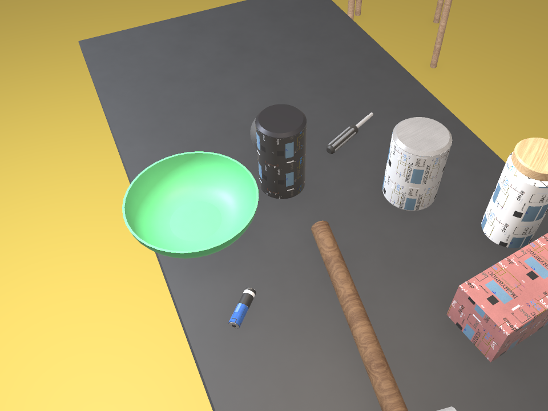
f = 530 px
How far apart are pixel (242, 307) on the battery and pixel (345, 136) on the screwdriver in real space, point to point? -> 33 cm or so.
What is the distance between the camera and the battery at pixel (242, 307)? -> Close to 61.6 cm.
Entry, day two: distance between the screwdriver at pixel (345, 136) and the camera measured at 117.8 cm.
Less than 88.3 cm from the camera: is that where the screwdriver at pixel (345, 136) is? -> Nope
